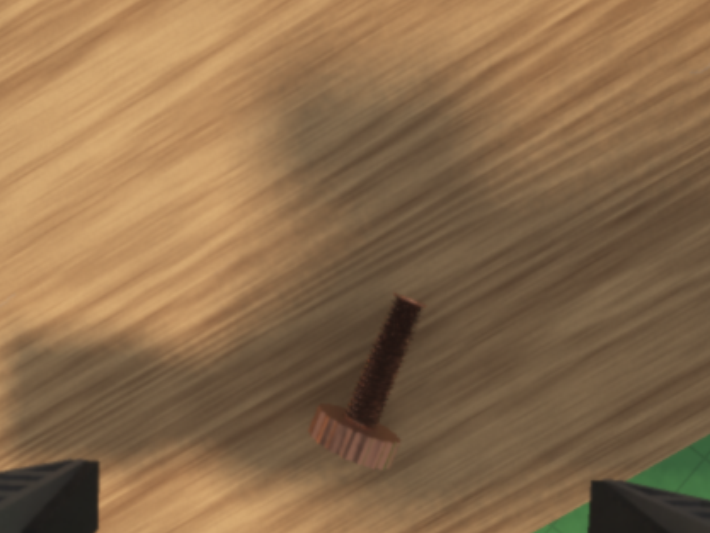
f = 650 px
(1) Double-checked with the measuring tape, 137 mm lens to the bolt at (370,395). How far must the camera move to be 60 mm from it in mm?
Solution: That would be 77 mm.
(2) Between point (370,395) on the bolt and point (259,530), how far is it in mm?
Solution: I get 44 mm.
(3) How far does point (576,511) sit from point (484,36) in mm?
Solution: 111 mm
